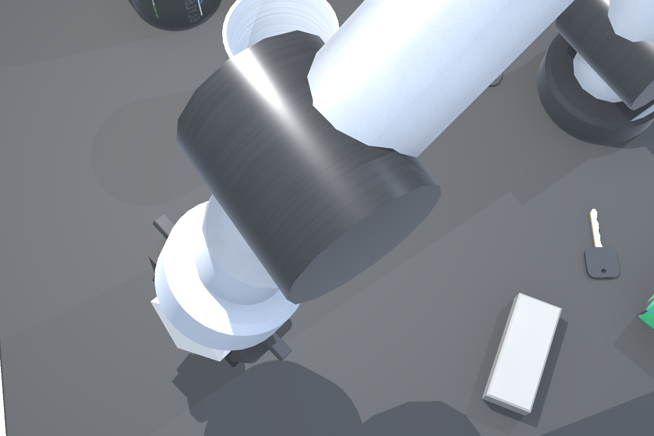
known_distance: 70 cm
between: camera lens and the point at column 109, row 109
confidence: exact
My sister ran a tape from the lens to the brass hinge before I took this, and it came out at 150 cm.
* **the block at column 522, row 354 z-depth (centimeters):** 61
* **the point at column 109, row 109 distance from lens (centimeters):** 70
